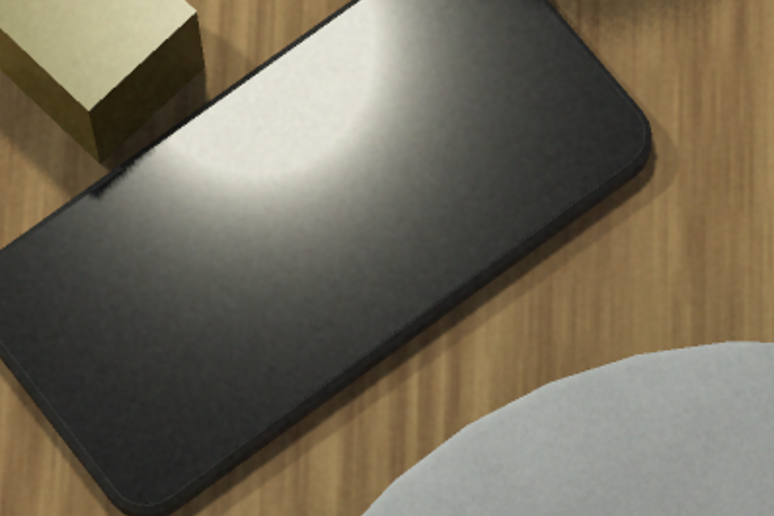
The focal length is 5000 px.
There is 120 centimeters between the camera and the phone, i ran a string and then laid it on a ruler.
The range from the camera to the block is 119.3 centimeters.
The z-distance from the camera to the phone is 120 centimeters.
